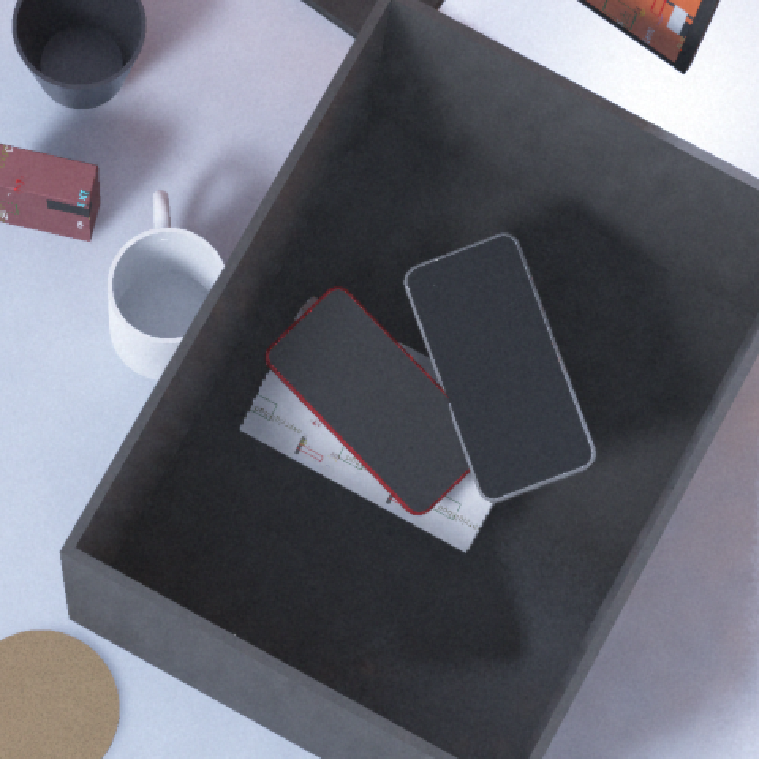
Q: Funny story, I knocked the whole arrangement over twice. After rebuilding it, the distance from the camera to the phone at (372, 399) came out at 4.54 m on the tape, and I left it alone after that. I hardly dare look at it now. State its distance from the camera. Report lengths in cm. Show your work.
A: Depth: about 454.0 cm, as given
There's nothing to calculate: the depth is 454.0 cm.
